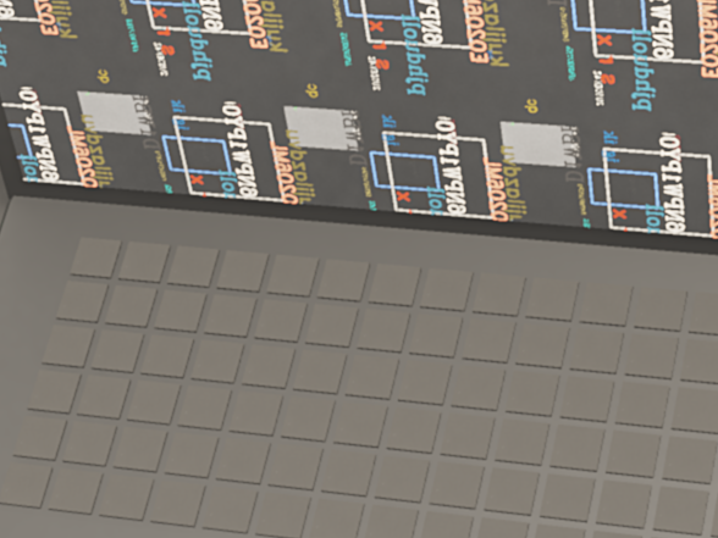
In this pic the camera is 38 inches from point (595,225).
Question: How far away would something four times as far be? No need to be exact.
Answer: 152 inches

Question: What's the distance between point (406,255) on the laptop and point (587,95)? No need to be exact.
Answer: about 4 inches

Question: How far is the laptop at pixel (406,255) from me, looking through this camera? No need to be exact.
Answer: about 39 inches

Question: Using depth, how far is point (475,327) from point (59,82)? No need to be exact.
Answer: about 7 inches

